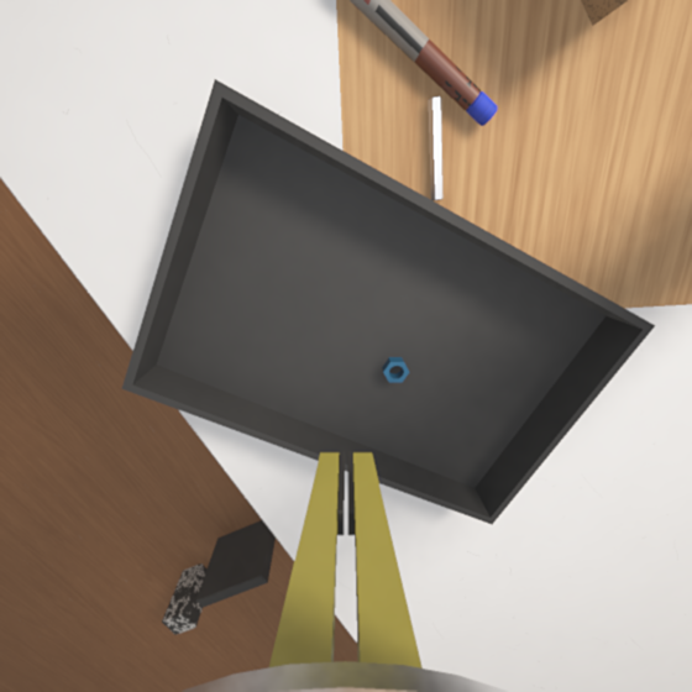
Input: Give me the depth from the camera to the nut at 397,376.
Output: That's 25.1 centimeters.
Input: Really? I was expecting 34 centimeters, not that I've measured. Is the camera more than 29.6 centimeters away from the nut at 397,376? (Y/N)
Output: N.
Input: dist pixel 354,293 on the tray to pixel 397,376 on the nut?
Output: Roughly 6.8 centimeters in a straight line.
